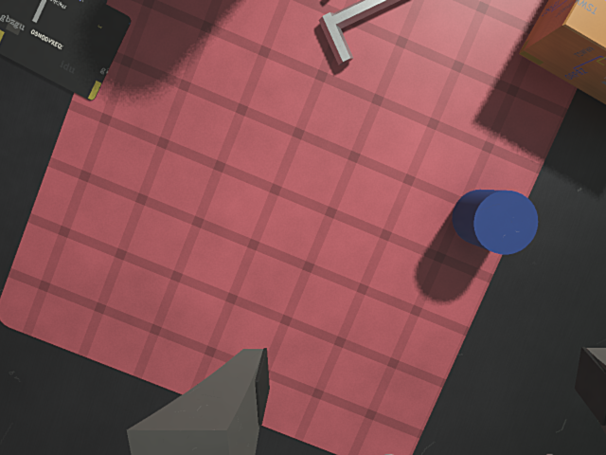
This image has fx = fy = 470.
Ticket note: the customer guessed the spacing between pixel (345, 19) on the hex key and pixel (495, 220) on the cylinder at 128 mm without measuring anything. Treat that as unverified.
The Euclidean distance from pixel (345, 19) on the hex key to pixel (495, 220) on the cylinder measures 140 mm.
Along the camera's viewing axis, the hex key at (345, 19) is 269 mm out.
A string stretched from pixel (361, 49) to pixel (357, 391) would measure 209 mm.
